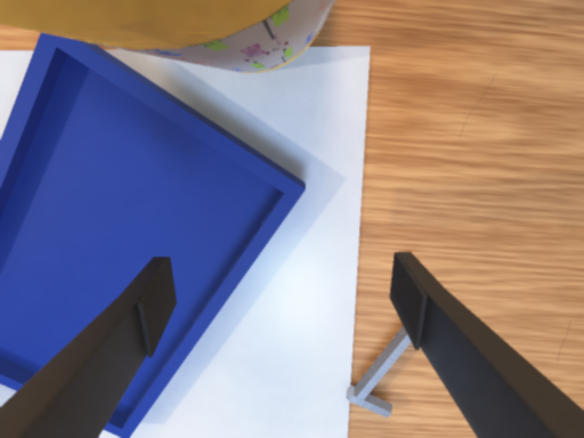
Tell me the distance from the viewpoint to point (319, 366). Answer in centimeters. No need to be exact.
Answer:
21
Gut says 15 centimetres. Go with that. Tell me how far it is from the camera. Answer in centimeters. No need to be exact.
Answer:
21
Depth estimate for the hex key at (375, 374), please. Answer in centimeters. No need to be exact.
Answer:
20
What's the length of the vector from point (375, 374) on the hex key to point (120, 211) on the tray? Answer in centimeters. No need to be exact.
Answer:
16
